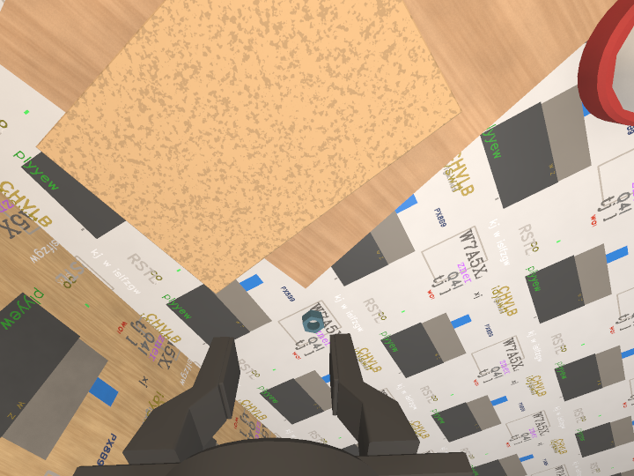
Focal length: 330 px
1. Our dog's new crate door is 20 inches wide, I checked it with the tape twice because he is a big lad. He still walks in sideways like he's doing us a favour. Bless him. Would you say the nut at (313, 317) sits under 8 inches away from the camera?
no
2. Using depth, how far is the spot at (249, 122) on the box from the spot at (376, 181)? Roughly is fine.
The distance is about 5 inches.
